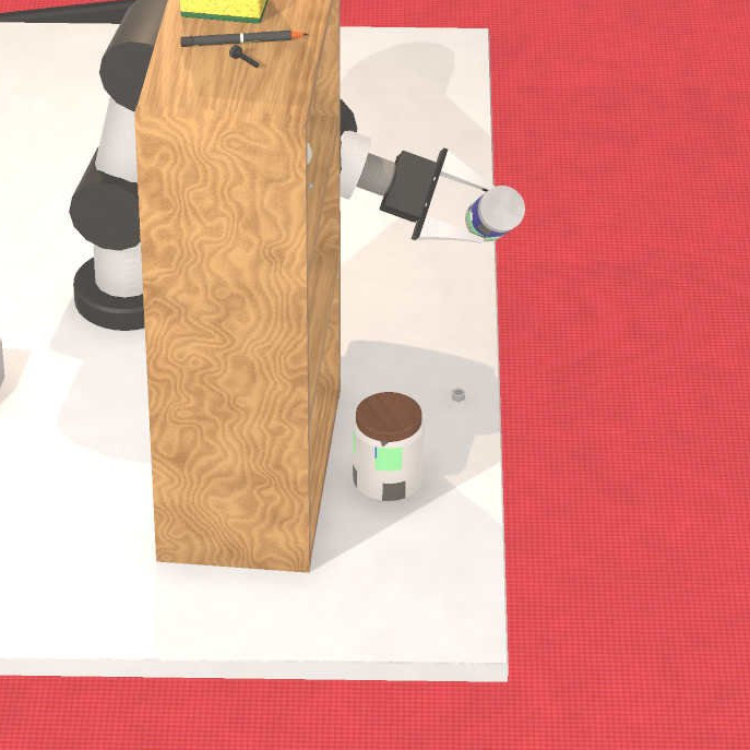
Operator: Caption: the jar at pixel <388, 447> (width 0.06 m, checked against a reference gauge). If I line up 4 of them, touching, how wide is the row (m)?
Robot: 0.24
